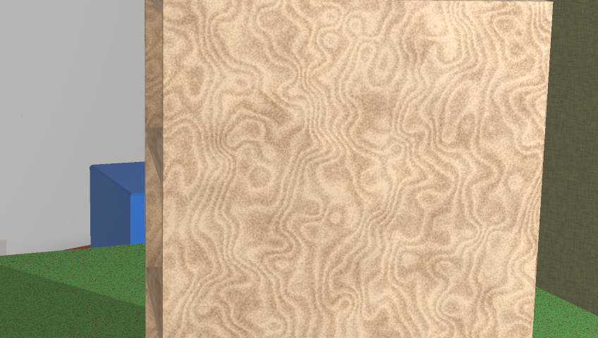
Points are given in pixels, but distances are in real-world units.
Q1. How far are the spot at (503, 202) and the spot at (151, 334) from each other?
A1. 40.4 cm

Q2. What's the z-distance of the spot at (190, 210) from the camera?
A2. 101.6 cm

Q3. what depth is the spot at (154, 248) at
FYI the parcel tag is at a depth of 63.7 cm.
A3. 125.1 cm

